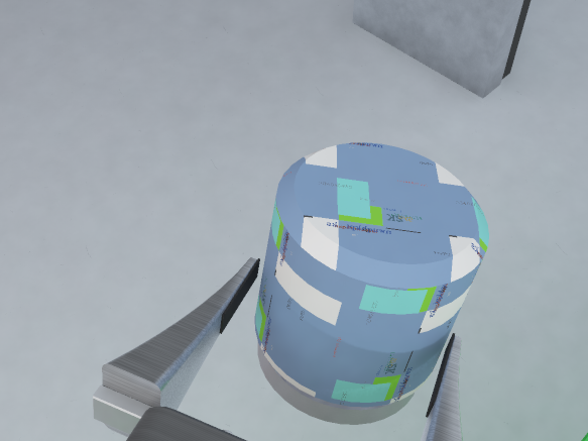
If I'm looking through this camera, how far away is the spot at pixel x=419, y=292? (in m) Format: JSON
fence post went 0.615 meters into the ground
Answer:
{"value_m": 0.262}
